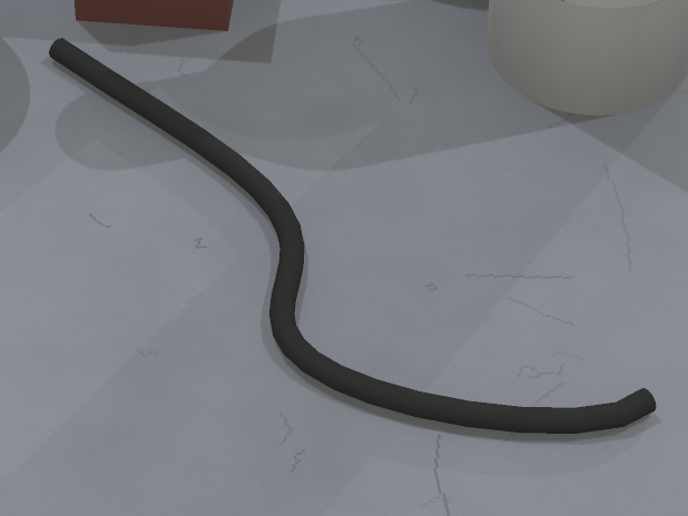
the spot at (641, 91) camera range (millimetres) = 733
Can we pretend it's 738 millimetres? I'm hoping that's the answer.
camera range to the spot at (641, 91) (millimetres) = 733
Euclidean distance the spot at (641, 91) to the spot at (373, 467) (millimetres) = 151
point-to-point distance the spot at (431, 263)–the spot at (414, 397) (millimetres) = 53
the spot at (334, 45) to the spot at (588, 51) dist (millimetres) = 79
